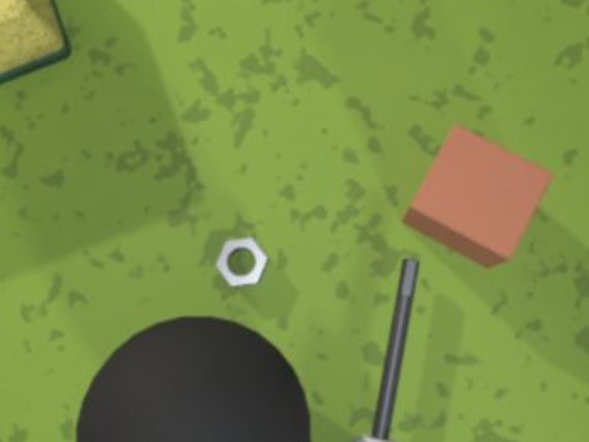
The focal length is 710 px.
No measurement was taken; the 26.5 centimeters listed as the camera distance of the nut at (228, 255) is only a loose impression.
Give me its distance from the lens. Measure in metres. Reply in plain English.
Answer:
Relative to the camera, the nut at (228, 255) sits at a depth of 0.204 metres.
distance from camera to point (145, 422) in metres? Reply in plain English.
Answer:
The range from the camera to point (145, 422) is 0.15 metres.
